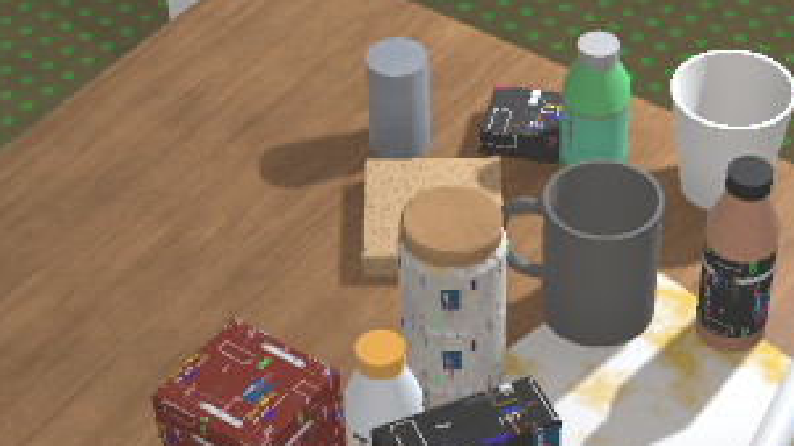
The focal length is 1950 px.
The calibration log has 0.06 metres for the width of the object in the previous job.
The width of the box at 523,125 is 0.06 metres.
